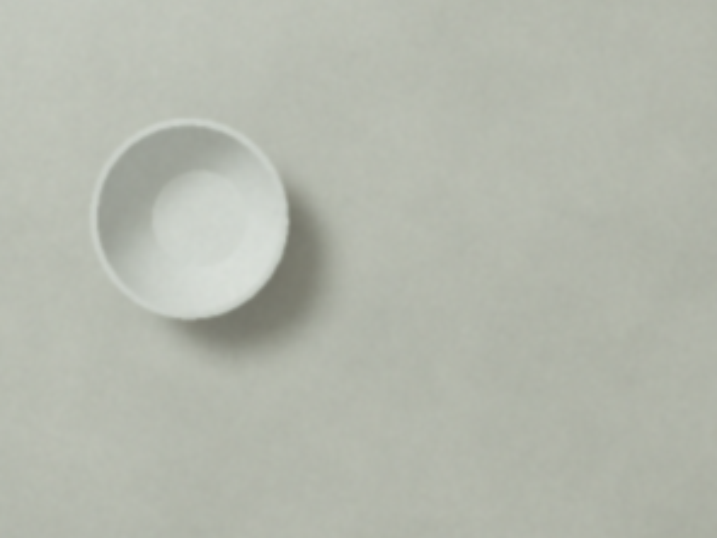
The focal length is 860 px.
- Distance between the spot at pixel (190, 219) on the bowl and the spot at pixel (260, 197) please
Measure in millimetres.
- Around 38 millimetres
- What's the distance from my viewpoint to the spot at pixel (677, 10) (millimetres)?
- Around 417 millimetres
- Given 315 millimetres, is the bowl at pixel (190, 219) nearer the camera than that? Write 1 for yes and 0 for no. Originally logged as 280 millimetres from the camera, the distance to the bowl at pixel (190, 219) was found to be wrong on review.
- 0
